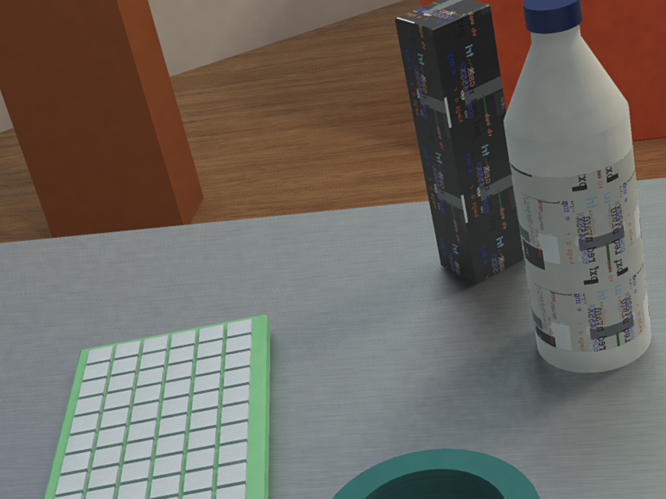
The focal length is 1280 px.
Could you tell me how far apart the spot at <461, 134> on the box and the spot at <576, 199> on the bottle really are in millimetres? 136
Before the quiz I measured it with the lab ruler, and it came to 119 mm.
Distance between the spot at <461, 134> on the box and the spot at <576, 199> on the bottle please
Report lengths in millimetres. 119
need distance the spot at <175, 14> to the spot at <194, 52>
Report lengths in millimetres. 106
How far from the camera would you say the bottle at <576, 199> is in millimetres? 608
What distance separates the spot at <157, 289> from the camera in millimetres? 827
